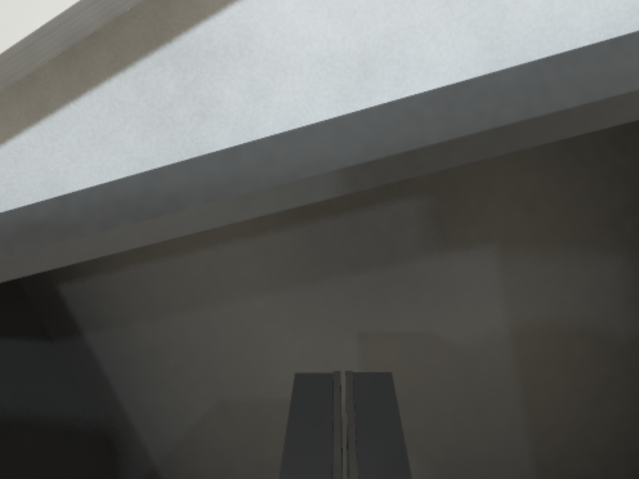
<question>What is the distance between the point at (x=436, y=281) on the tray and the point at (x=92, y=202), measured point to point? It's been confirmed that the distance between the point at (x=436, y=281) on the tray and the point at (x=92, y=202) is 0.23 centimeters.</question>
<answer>About 8 centimeters, going by the photo. Is 0.23 centimeters a typo?</answer>
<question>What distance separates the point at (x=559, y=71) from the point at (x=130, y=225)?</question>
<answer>7.6 centimeters</answer>
